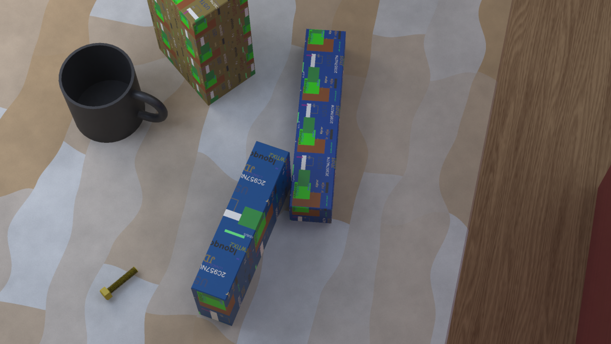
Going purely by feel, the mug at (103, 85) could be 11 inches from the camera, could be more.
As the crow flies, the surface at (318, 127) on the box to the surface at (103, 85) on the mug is 10 inches.
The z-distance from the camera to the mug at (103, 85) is 50 inches.
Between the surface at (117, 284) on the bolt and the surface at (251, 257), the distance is 6 inches.
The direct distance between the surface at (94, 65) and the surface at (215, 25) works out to 7 inches.
